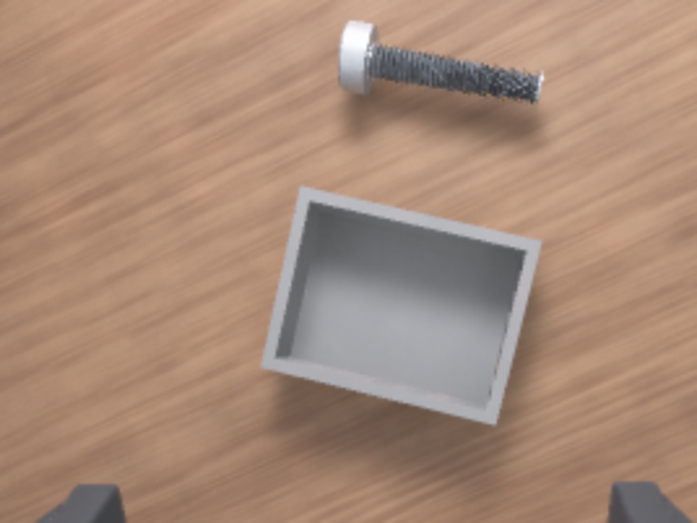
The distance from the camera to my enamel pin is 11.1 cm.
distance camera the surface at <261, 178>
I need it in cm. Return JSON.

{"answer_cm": 39.2}

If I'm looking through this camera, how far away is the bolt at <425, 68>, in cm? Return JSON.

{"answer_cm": 36.1}

